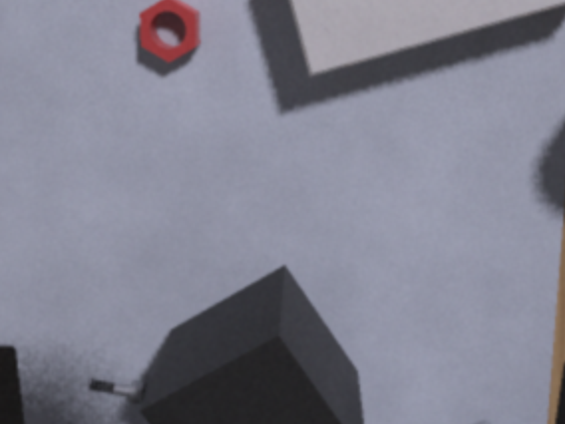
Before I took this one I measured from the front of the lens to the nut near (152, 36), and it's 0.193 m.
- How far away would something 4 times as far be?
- 0.772 m.
